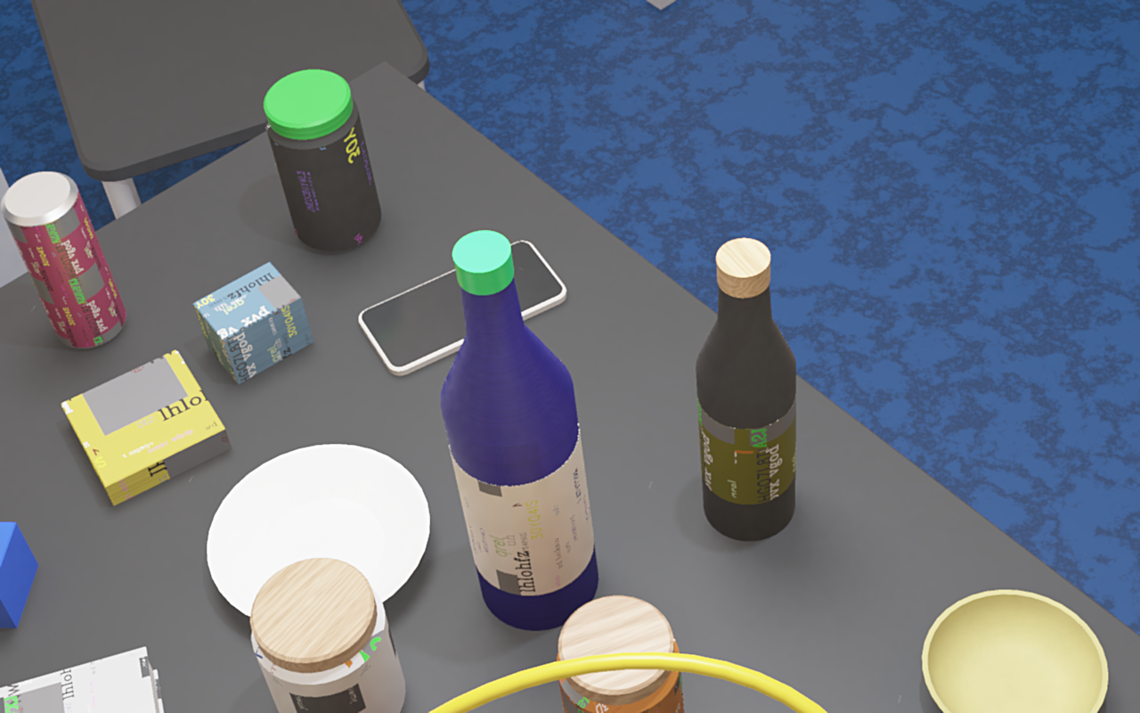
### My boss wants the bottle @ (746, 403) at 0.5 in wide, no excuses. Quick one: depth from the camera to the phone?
The phone sits about 52.3 in away.

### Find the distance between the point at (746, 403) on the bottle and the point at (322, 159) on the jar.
Straight line: 15.9 in.

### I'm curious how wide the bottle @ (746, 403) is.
Just about 2.3 in.

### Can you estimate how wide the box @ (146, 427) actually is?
About 3.5 in.

